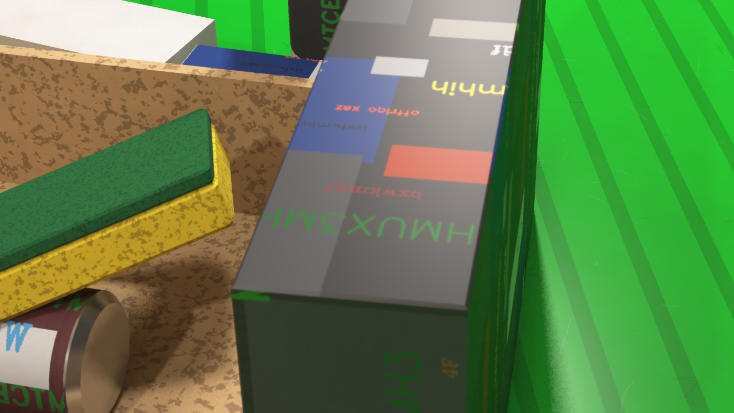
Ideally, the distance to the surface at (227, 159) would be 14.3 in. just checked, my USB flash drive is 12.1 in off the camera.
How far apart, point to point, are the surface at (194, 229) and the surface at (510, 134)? 5.6 in
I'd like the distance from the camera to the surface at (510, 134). 16.5 in
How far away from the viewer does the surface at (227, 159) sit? 22.2 in
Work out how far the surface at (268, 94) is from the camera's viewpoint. 24.2 in
